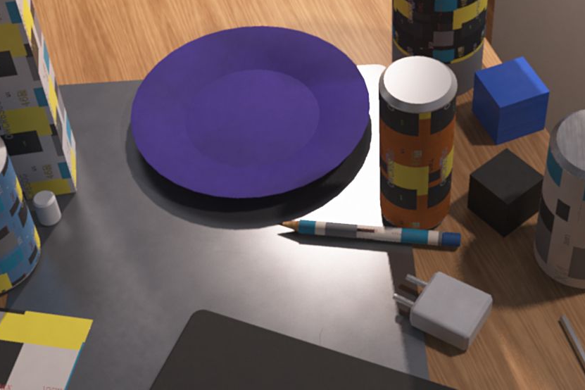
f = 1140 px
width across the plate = 0.19 metres.
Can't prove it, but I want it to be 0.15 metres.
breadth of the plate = 0.19 metres.
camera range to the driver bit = 0.77 metres.
